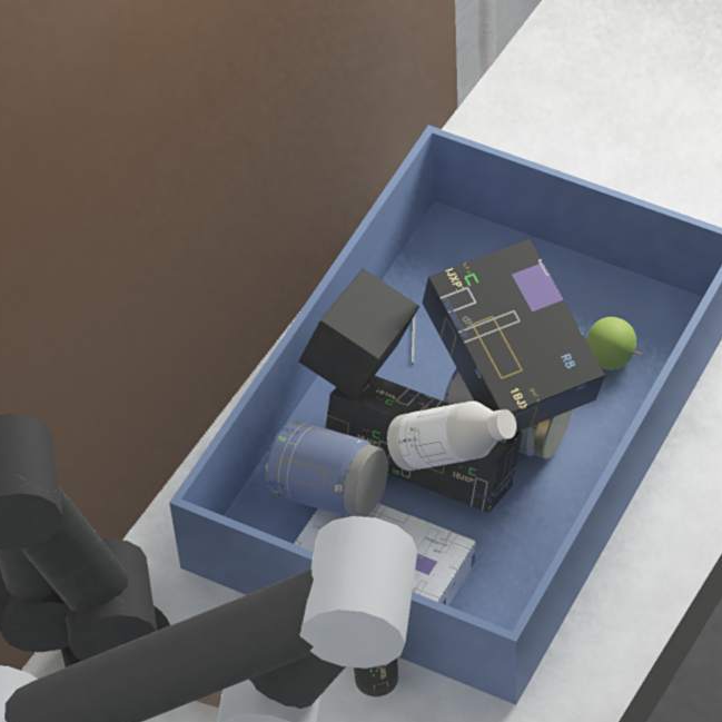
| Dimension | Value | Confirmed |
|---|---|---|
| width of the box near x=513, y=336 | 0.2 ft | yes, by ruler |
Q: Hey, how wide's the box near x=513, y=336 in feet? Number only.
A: 0.2
